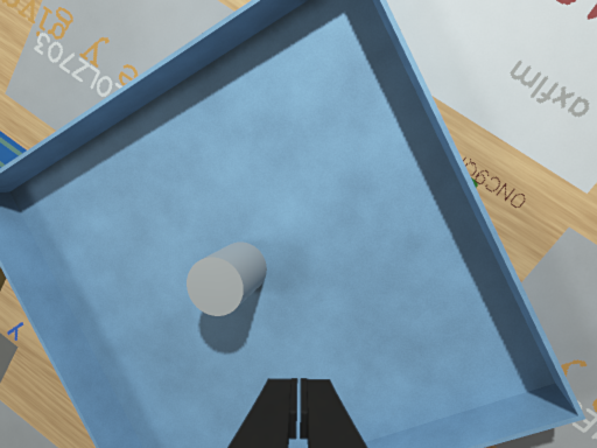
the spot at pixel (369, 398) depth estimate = 0.28 m
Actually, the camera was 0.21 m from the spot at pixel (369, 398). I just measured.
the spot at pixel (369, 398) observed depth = 0.21 m
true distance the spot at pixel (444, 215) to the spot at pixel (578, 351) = 0.08 m
